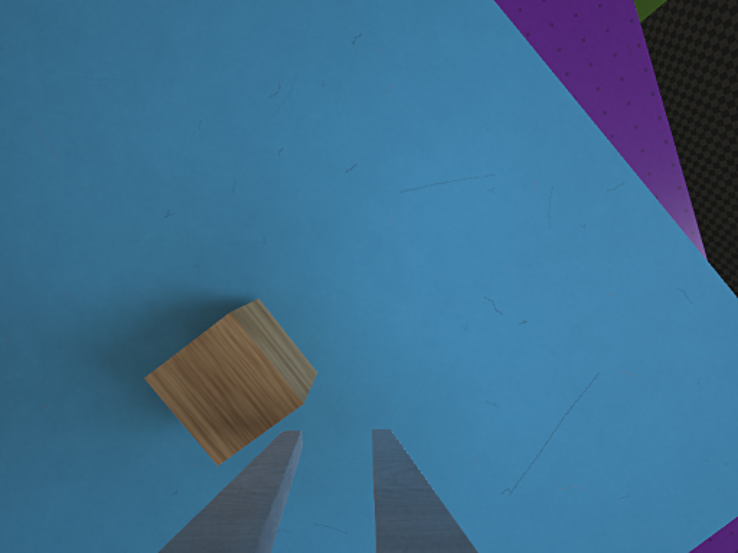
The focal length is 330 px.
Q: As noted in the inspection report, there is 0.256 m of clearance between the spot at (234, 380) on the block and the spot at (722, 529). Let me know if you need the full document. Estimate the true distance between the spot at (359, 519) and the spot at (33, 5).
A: 0.291 m
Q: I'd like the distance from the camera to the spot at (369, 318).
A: 0.161 m
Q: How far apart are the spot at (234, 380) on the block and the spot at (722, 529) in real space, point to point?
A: 0.256 m
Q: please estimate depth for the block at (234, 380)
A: 0.132 m
